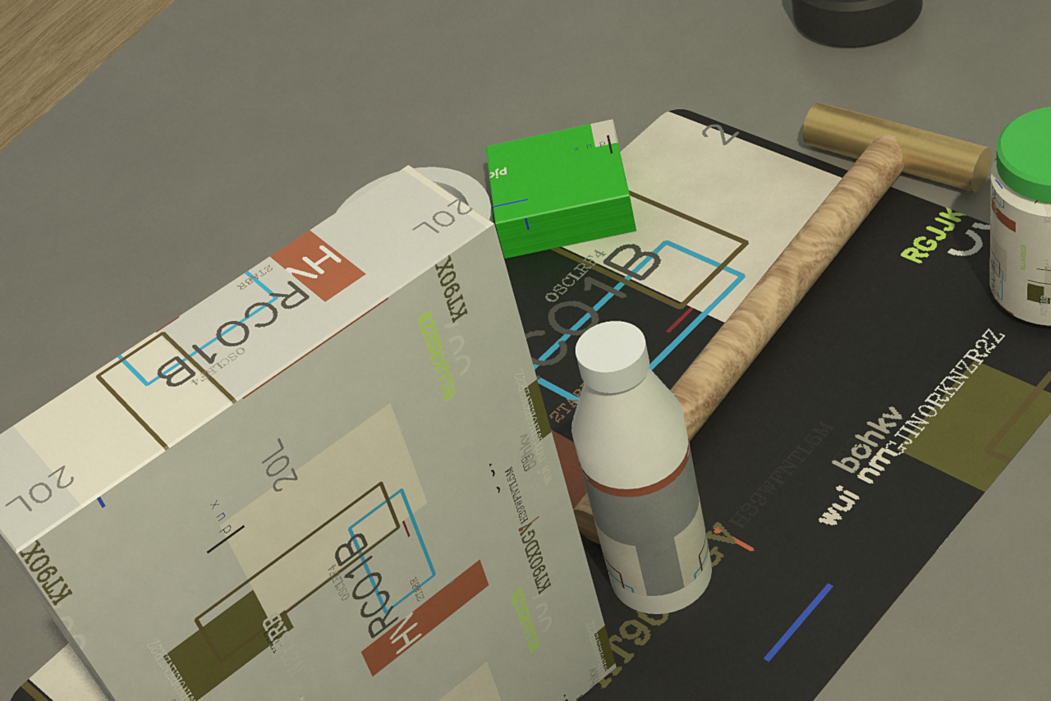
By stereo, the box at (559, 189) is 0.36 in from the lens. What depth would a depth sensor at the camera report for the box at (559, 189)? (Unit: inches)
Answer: Roughly 38.6 in. The 0.36 in figure must have the wrong number or unit.
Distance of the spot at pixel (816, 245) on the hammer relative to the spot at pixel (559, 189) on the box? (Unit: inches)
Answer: Somewhere around 6.4 in.
